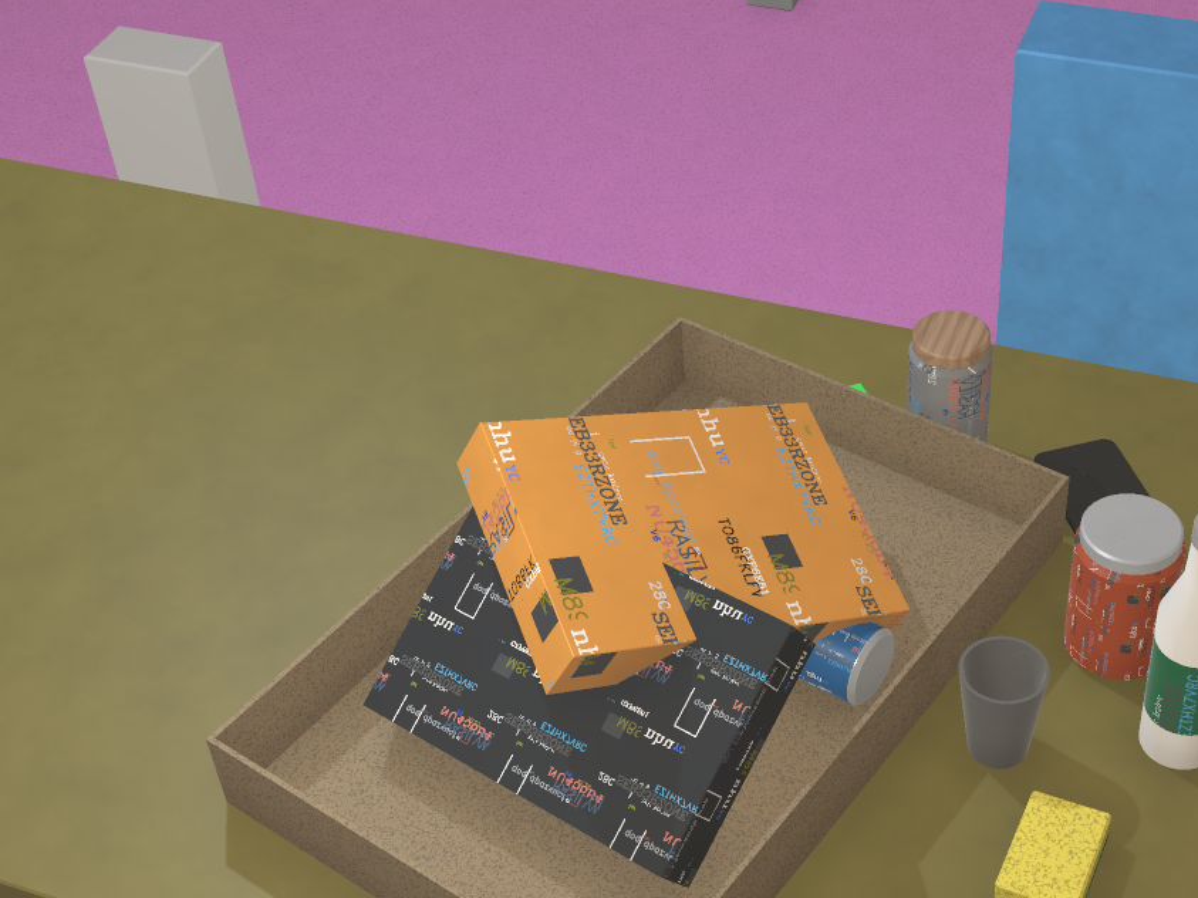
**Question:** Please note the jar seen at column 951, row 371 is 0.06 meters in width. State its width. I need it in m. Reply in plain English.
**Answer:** The width across the jar seen at column 951, row 371 works out to 0.06 meters.

